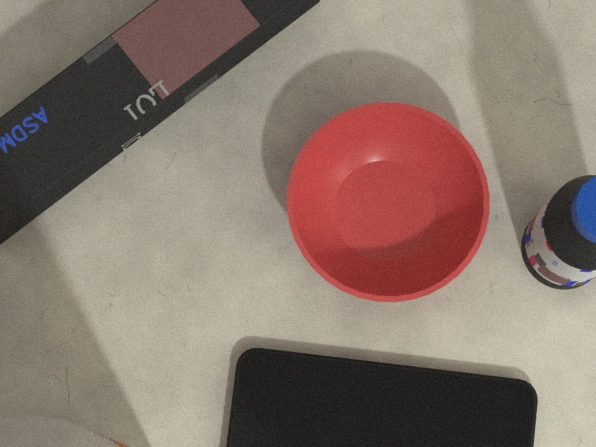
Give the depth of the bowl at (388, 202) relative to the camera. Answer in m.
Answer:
roughly 0.882 m
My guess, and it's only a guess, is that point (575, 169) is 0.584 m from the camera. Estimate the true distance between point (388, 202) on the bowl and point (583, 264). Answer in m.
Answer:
roughly 0.126 m
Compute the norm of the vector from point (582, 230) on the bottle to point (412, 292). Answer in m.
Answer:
roughly 0.113 m
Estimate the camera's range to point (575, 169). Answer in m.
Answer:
roughly 0.891 m
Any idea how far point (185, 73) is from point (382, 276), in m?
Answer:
roughly 0.143 m
